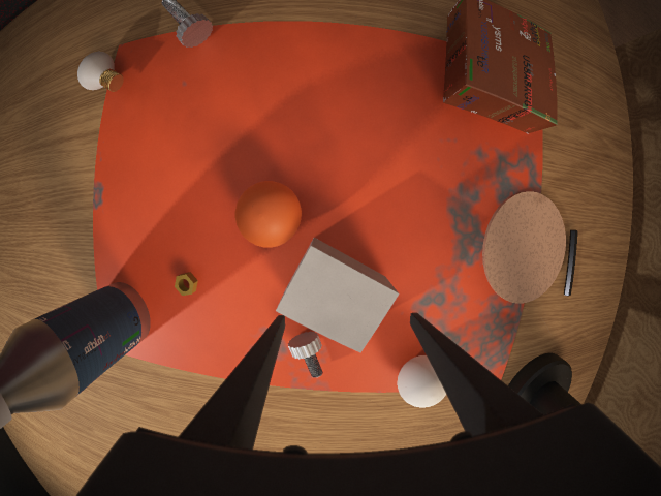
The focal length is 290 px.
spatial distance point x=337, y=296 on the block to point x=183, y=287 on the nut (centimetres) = 12.7
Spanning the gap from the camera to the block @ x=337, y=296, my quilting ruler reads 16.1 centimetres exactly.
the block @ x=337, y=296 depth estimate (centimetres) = 16.1
